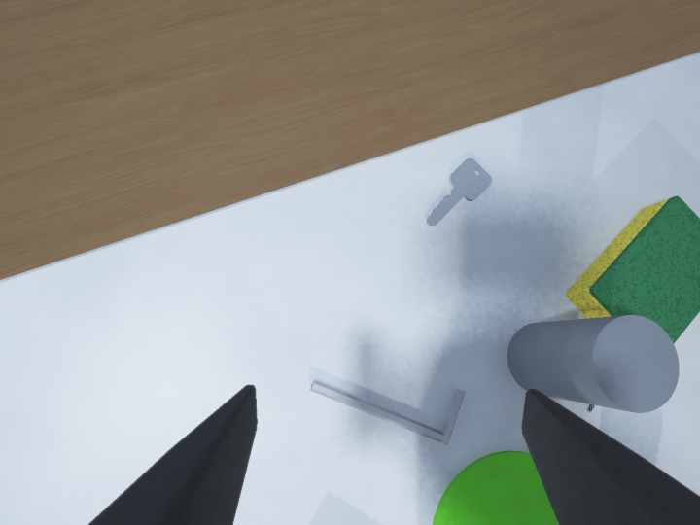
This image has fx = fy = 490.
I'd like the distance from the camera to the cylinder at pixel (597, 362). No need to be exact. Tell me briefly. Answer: The cylinder at pixel (597, 362) sits about 22 cm away.
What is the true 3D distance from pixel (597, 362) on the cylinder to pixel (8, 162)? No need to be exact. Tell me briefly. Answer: Estimated: 127 cm.
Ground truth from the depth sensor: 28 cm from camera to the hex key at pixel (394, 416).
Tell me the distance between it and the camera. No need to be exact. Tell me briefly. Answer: According to the information above, 28 cm.
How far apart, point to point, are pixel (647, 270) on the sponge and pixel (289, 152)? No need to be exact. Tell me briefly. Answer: I get 101 cm.
